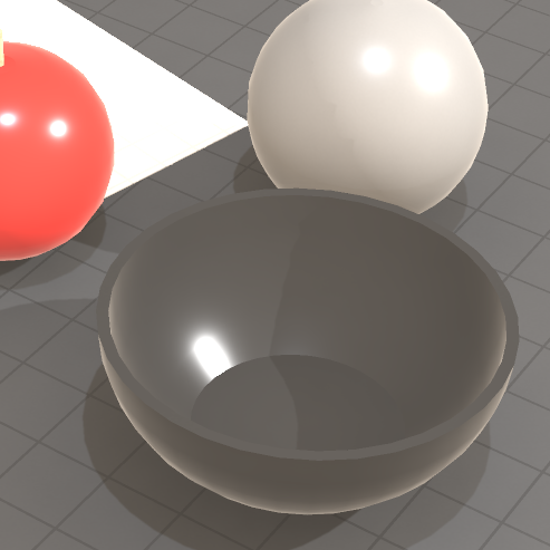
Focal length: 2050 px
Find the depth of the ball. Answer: 53.7 cm
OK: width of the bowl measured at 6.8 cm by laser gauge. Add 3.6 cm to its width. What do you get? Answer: 10.4 cm
